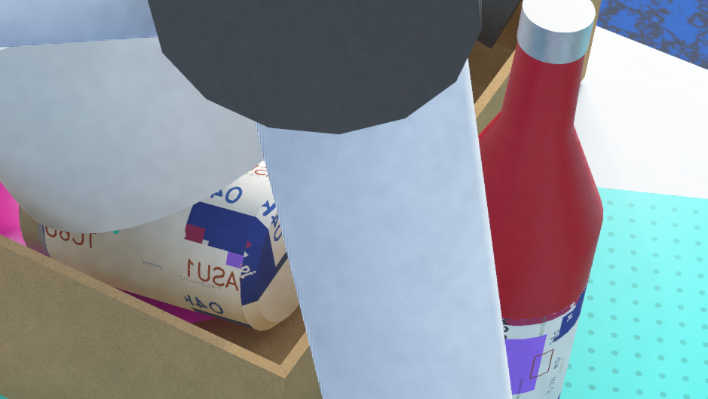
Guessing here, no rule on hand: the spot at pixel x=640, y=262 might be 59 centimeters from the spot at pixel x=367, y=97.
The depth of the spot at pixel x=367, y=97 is 47 centimeters.
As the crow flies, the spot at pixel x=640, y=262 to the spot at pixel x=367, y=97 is 64 centimeters.
